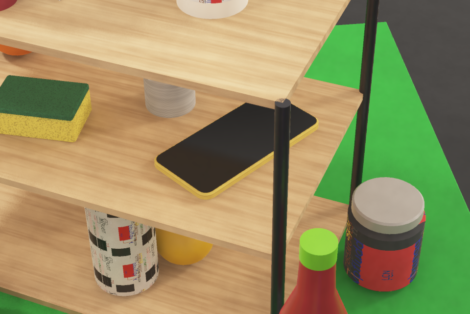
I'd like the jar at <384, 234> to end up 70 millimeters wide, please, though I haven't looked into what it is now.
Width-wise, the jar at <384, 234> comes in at 77 millimeters.
